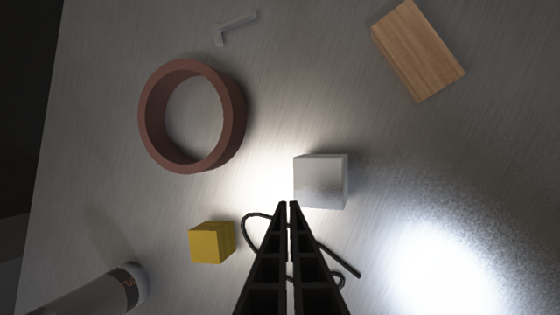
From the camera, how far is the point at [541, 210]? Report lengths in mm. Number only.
165

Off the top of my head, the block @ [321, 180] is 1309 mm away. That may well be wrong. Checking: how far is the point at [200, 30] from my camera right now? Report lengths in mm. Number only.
231

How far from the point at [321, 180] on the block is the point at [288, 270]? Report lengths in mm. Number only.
96

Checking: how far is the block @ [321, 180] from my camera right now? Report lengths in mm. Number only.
172

